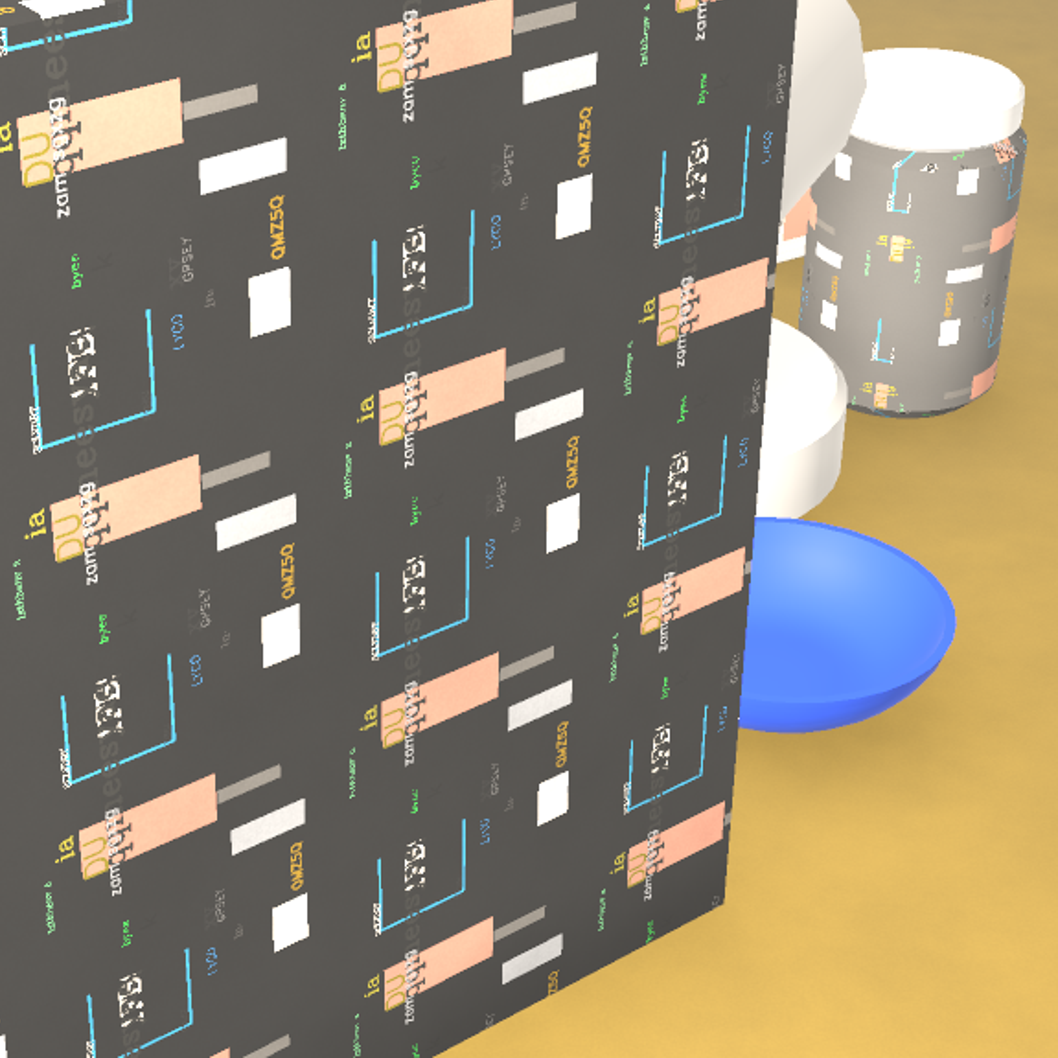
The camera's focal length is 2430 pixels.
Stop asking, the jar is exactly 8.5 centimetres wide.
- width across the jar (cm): 8.5
